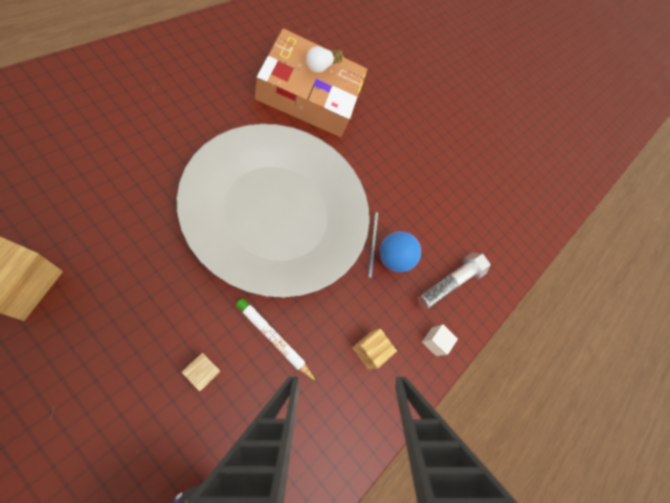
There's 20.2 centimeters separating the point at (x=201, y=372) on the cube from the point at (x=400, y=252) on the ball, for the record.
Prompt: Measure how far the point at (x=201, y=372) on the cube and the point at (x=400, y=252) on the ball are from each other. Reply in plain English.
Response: From the point at (x=201, y=372) on the cube to the point at (x=400, y=252) on the ball it is 20.2 centimeters.

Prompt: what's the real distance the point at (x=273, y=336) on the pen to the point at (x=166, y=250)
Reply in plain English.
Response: The direct distance between the point at (x=273, y=336) on the pen and the point at (x=166, y=250) works out to 12.2 centimeters.

